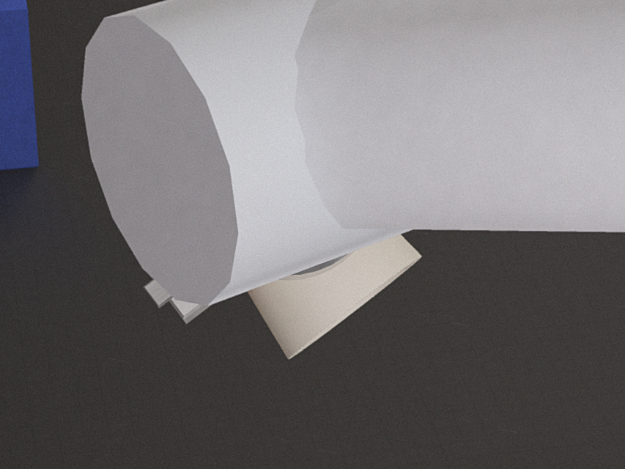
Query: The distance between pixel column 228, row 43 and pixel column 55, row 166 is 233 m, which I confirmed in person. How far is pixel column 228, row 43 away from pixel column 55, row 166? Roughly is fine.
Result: Roughly 233 cm. The 233 m figure must have the wrong number or unit.
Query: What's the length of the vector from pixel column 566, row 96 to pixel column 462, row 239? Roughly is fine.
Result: around 222 cm
